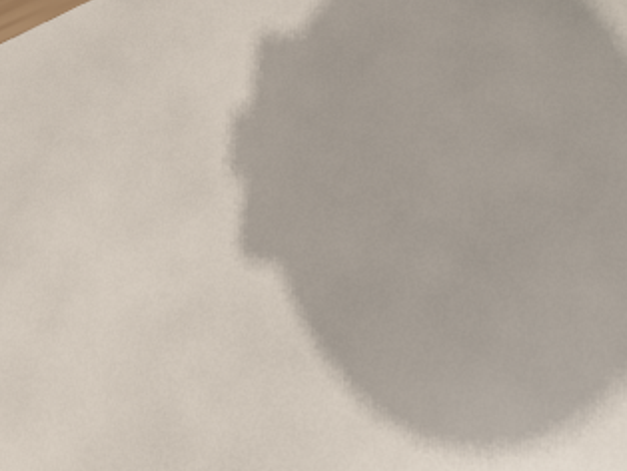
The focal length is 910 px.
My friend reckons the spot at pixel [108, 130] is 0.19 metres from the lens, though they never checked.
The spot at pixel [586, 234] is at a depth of 0.2 metres.
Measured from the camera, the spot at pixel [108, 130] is 0.24 metres away.
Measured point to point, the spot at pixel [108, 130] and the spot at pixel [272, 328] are 0.07 metres apart.
